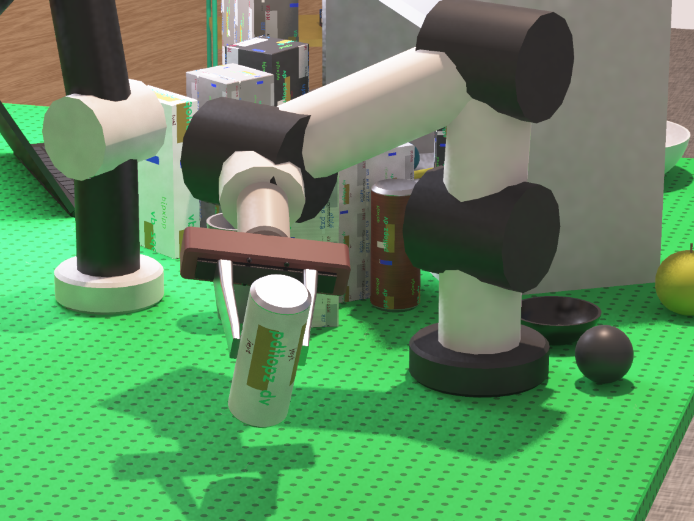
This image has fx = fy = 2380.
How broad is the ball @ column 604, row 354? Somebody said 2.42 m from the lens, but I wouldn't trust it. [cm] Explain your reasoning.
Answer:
Depth ≈ 229.3 cm
Edges: (575, 354), (633, 354)
Size in the image = 633 - 575 = 58 px
Physical size = depth × size in the image / focal length = 229.3 × 58 / 2380 = 5.6 cm
